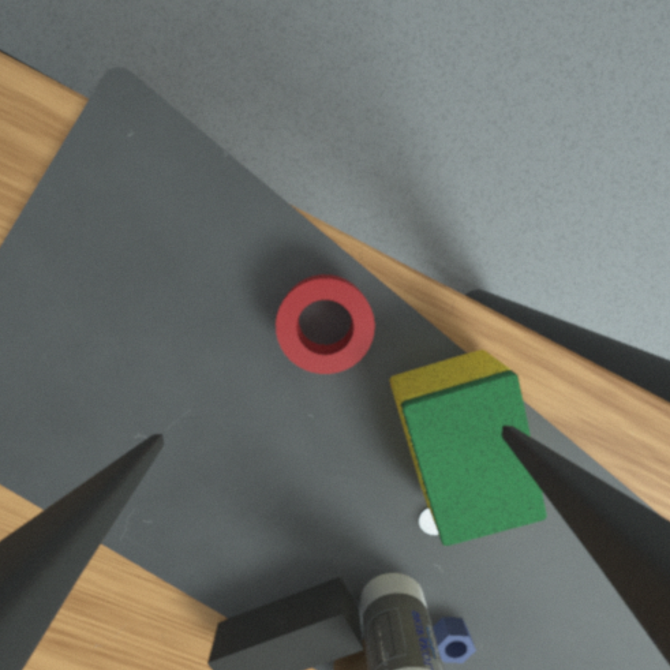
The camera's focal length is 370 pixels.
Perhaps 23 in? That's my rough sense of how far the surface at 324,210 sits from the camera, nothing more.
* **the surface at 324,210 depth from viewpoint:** 31.1 in
